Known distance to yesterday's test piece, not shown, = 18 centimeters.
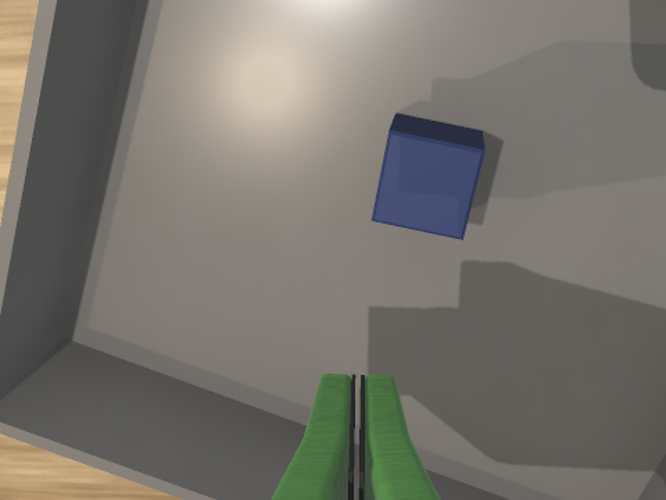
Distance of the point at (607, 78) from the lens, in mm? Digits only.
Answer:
257
